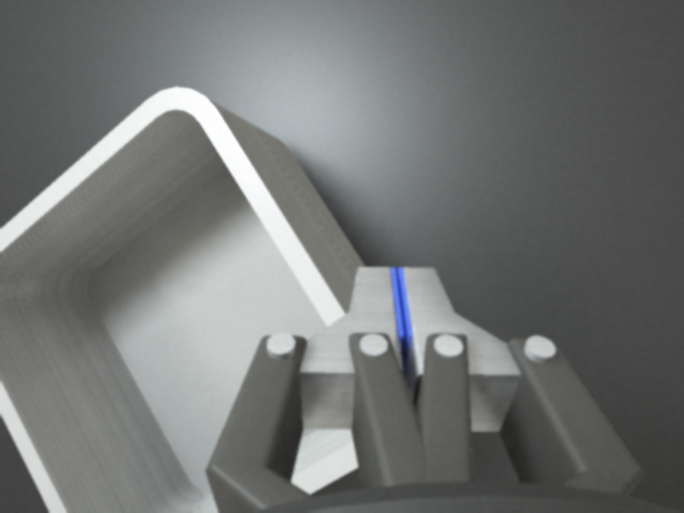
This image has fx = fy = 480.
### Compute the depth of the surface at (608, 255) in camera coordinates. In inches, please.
8 inches

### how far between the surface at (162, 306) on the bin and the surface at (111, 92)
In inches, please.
4.8 inches

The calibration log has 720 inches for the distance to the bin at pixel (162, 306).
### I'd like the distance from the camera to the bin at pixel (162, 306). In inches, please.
That 720 inches doesn't fit this picture. I'd estimate 10.1 inches.

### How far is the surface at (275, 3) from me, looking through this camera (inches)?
9.5 inches

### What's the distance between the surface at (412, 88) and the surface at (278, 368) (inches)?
7.1 inches

